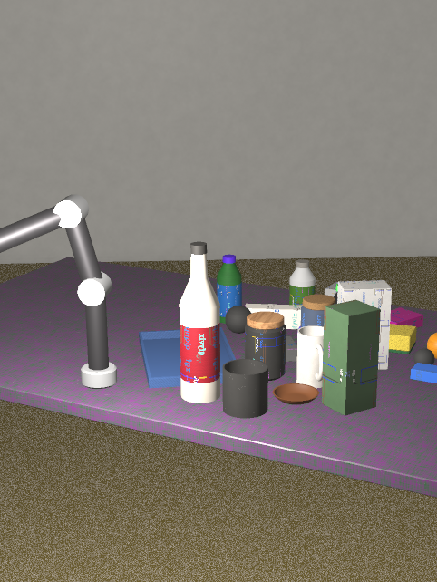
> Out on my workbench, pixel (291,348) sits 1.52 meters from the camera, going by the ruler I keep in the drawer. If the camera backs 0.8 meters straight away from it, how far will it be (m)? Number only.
2.32
